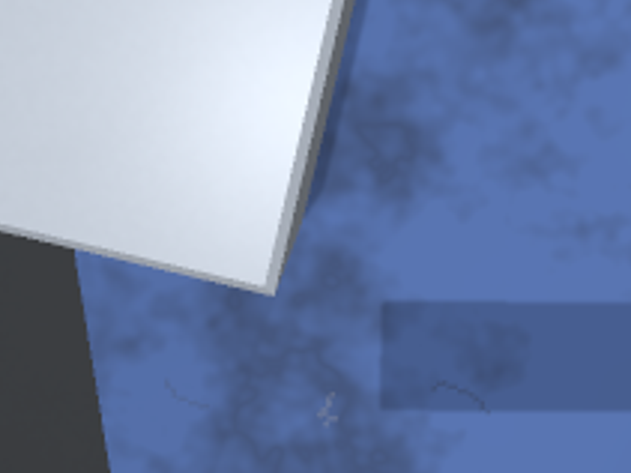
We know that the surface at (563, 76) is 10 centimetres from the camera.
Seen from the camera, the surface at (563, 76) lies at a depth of 10 centimetres.
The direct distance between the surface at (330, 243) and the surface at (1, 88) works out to 4 centimetres.
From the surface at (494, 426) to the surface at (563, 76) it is 3 centimetres.
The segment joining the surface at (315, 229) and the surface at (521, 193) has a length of 2 centimetres.
